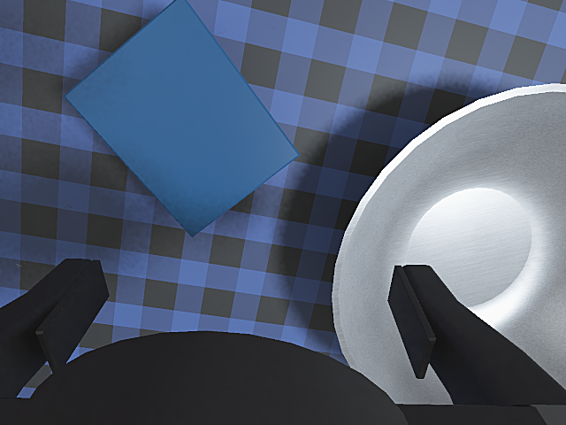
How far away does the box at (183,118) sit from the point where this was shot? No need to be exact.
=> 5 in
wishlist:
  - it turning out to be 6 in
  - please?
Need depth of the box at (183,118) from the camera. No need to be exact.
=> 5 in
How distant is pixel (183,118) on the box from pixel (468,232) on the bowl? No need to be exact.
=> 6 in
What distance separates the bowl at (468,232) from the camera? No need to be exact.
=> 8 in
